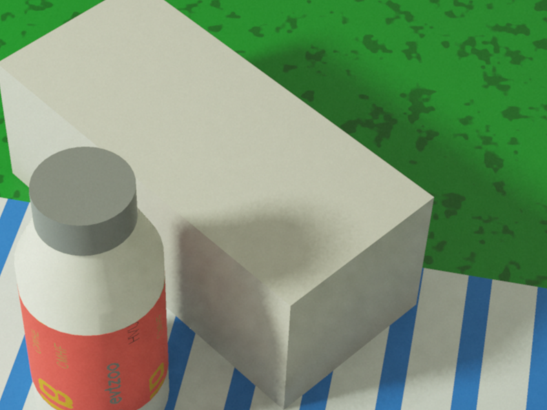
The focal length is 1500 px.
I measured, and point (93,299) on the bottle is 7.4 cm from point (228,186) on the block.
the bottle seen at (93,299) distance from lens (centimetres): 42.8
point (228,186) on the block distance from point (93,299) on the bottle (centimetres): 7.4
